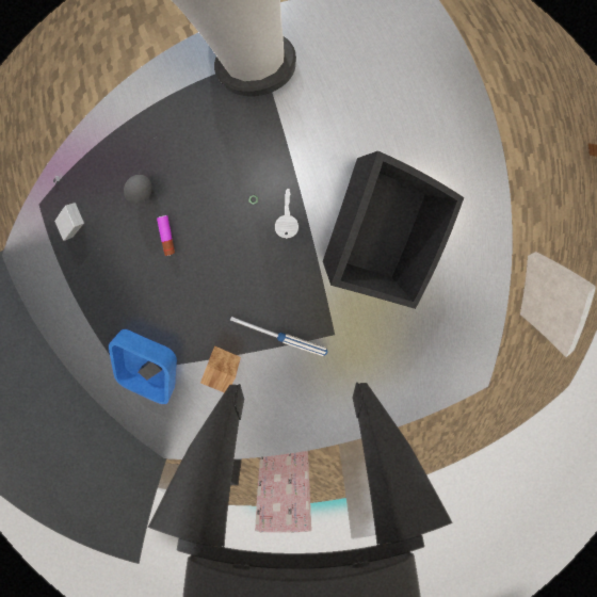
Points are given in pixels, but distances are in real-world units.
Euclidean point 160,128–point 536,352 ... 306.5 cm
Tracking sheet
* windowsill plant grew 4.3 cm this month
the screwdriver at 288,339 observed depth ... 32.7 cm
